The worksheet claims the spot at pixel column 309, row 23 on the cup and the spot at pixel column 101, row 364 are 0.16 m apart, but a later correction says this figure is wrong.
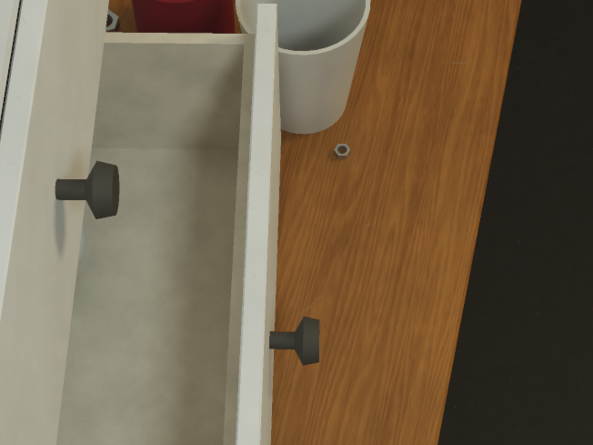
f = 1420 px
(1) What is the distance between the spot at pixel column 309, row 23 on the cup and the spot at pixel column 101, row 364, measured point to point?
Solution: 0.276 m or so.
